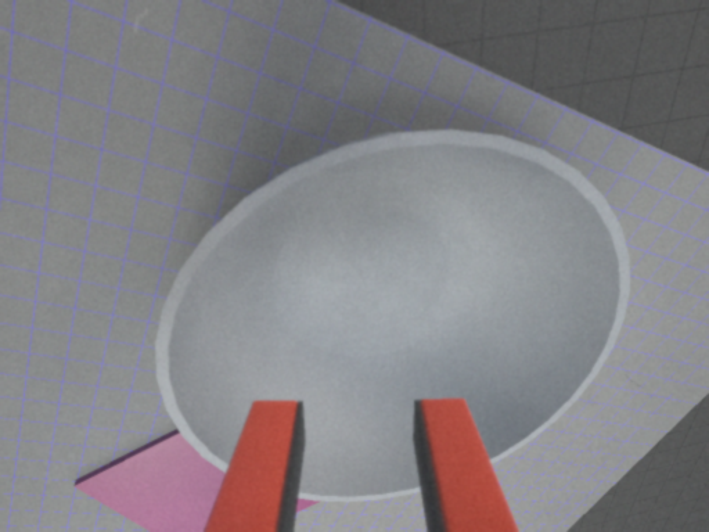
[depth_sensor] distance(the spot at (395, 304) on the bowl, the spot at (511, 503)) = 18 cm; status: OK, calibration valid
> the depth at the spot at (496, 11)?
about 14 cm
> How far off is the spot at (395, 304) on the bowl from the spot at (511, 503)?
18 cm
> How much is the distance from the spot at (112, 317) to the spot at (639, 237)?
about 20 cm
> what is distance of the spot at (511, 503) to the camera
about 29 cm
